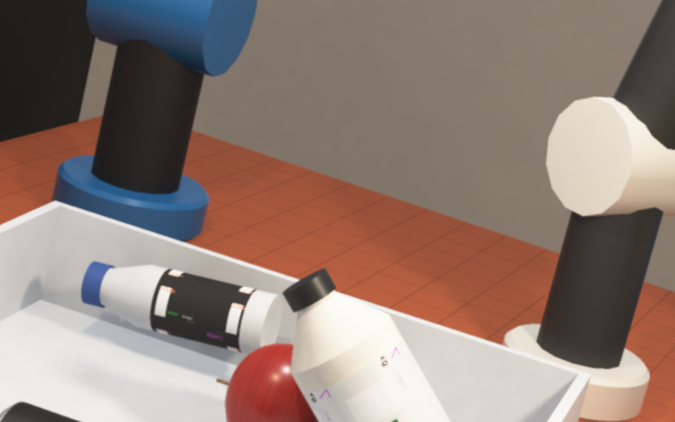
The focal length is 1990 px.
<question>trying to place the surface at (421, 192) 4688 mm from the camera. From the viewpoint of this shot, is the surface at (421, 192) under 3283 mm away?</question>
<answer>No</answer>
